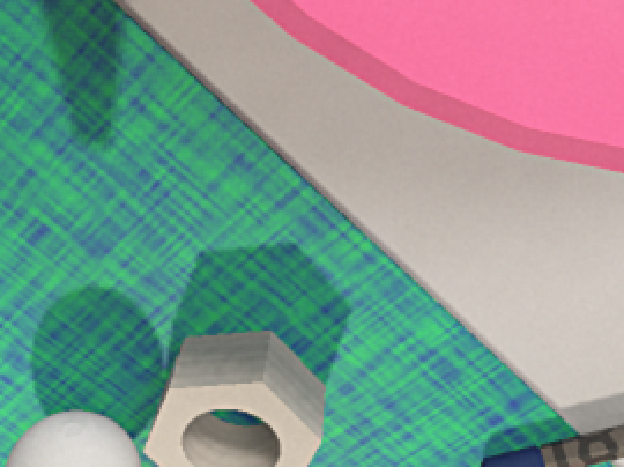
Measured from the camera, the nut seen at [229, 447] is 18.3 centimeters away.
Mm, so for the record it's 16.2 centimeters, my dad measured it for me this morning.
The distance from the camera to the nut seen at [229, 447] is 16.2 centimeters.
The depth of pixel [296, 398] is 14.9 centimeters.
